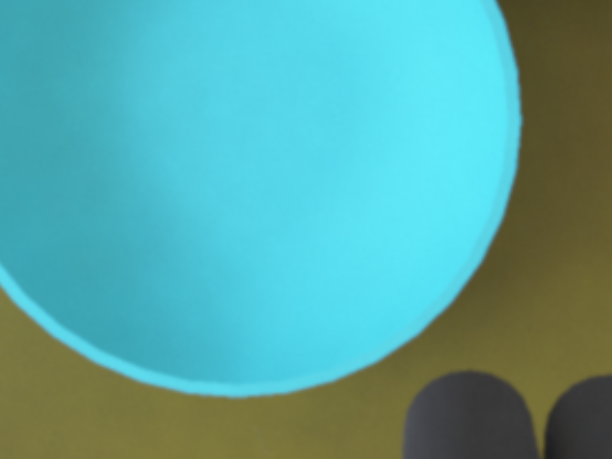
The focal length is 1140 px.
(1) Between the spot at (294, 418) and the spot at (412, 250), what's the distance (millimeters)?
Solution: 66
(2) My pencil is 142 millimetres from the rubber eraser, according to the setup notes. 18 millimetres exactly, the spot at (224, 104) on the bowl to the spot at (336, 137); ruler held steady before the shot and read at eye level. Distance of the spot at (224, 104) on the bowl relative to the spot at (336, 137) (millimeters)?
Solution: 18
